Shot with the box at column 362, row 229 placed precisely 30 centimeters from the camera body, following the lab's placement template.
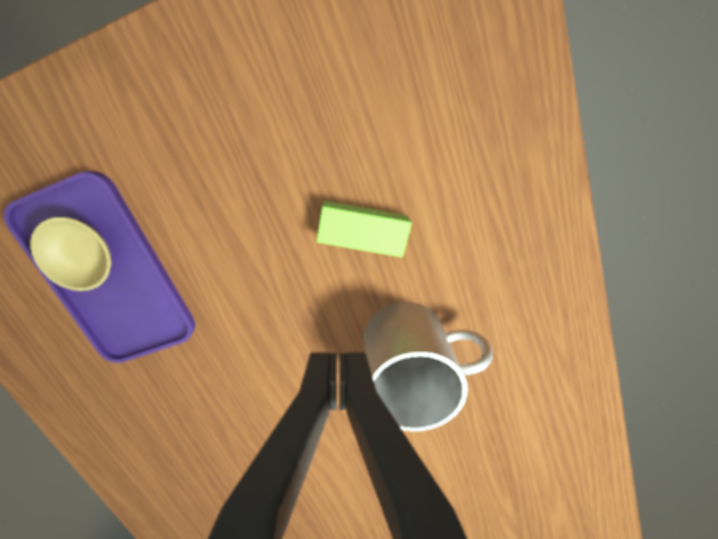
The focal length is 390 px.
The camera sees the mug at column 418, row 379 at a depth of 36 centimeters.
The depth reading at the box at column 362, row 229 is 30 centimeters.
